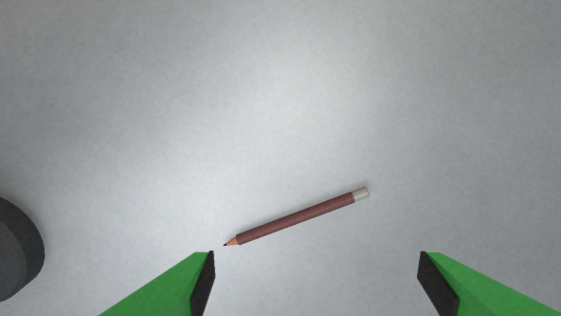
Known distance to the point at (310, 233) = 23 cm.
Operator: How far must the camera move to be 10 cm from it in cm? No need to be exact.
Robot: That would be 13 cm.
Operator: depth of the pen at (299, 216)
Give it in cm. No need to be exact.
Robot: Depth: 22 cm.
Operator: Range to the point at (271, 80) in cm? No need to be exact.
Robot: The depth is 20 cm.
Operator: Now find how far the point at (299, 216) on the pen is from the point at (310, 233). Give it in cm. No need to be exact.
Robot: 2 cm
